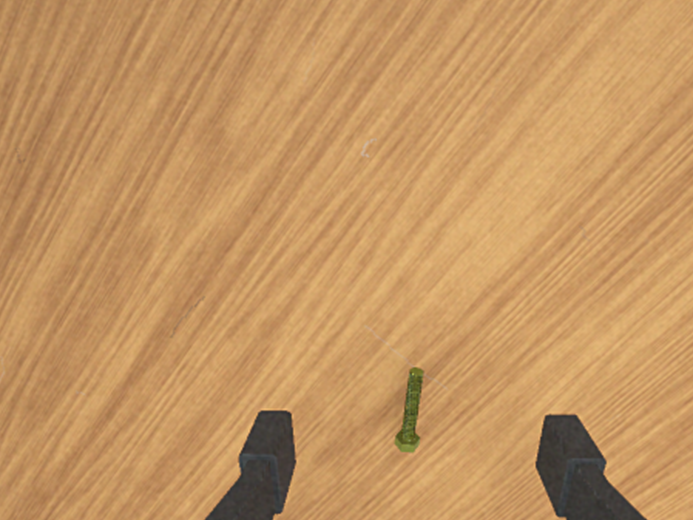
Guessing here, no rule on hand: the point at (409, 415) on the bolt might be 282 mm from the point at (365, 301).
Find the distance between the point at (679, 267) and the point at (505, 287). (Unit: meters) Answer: 0.065
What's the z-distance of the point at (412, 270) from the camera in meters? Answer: 0.154
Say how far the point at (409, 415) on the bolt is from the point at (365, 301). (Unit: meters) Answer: 0.051
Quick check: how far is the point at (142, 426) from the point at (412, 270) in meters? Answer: 0.136
